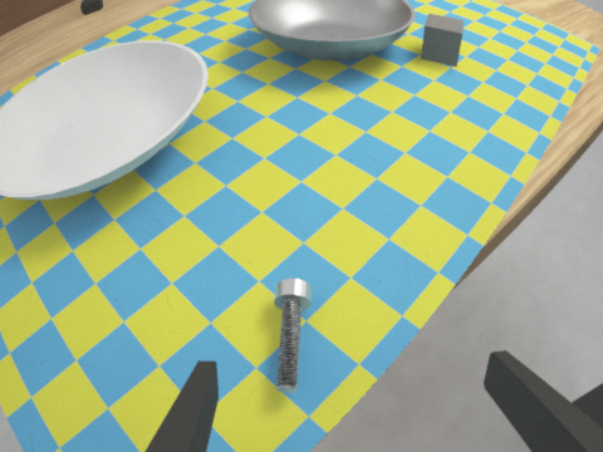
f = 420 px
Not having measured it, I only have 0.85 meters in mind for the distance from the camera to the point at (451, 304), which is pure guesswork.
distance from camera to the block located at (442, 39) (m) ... 0.287
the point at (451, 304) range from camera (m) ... 1.056
